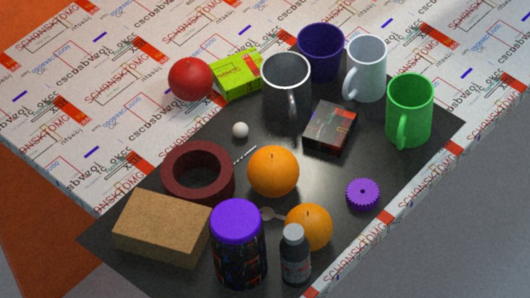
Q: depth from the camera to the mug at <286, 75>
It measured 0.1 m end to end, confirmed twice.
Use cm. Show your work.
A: Actual size ≈ 10.0 cm (as stated)
Edge pixels: (284, 51), (287, 117)
Apparent size = √((287 - 284)² + (117 - 51)²) = 66 px
Focal length ≈ 1200 px
Depth = focal length · actual size / apparent size = 1200 · 10.0 / 66 = 181.8 cm
